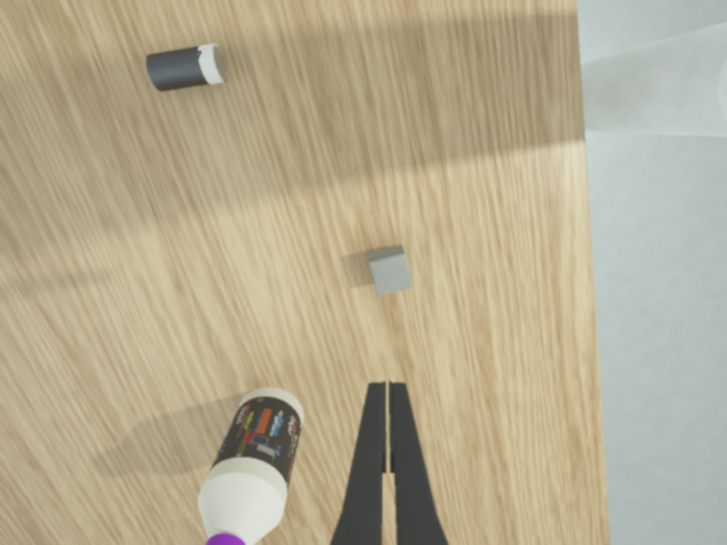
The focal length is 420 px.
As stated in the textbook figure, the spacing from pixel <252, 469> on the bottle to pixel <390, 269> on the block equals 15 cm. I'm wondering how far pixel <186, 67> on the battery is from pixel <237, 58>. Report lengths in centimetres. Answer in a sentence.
The vector from pixel <186, 67> on the battery to pixel <237, 58> has a length of 3.2 centimetres.
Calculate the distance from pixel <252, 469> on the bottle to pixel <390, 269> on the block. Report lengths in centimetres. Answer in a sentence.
Taking depth into account, pixel <252, 469> on the bottle and pixel <390, 269> on the block are 15 centimetres apart.
